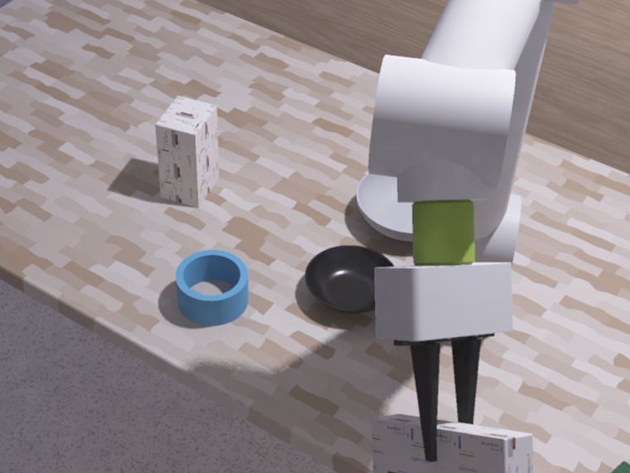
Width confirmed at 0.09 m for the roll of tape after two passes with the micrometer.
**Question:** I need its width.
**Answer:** Edge to edge, the roll of tape spans 0.09 m.

